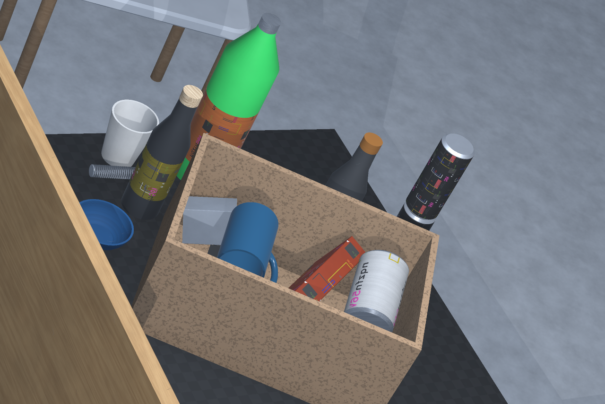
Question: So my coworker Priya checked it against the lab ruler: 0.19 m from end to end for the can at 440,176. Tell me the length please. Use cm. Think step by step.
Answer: Real size ≈ 19.0 cm (given)
There's nothing to calculate: the length is 19.0 cm.
